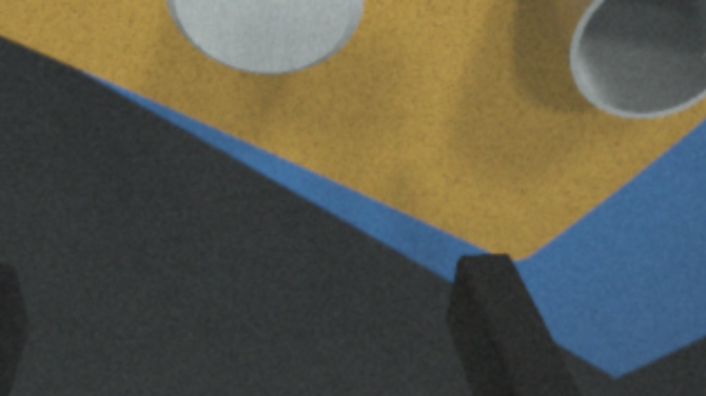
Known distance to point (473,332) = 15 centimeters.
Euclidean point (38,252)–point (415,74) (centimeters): 168
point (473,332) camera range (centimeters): 15
